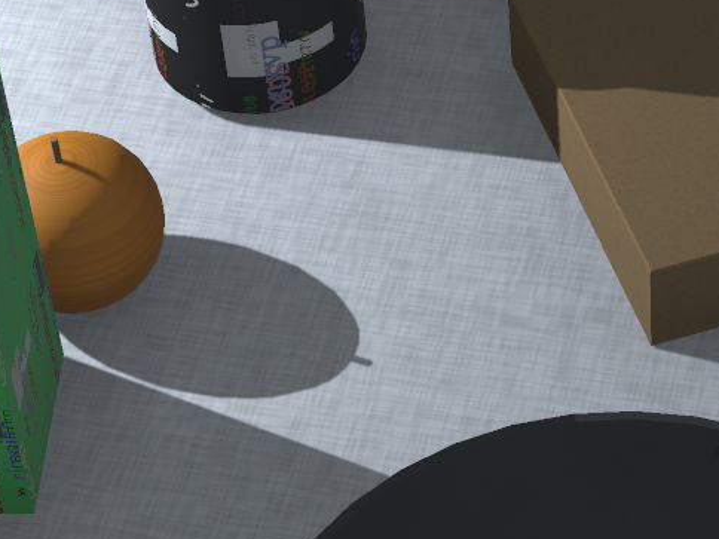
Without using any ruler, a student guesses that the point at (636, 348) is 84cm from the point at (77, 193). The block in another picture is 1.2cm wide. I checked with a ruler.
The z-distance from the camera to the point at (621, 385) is 103cm.
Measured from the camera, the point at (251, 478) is 102cm away.
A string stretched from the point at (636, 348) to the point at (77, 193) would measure 19cm.
